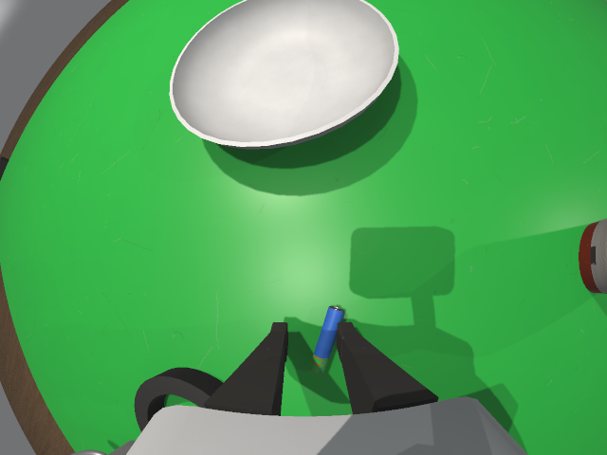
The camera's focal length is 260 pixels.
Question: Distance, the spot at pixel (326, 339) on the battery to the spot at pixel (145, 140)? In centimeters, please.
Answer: roughly 23.7 cm

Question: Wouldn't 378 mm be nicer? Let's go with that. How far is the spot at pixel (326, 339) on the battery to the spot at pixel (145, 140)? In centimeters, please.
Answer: roughly 23.7 cm

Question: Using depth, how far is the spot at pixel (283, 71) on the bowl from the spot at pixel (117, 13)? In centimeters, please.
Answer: roughly 48.9 cm

